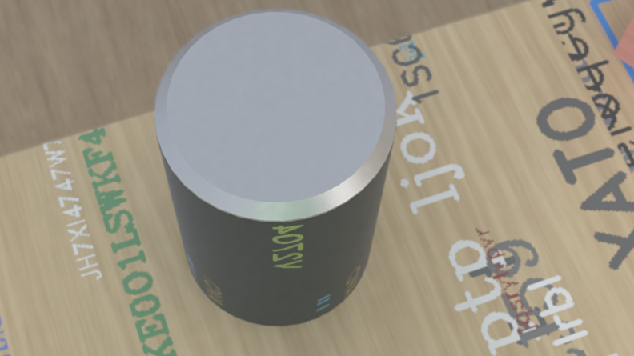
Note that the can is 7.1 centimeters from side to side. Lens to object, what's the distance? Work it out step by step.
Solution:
True size = 7.1 cm, as given
Edges: (158, 142), (382, 189)
Size in the image = √((382 - 158)² + (189 - 142)²) = 229 px
Focal length ≈ 1010 px
Depth = focal length × true size / size in the image = 1010 × 7.1 / 229 = 31.3 cm
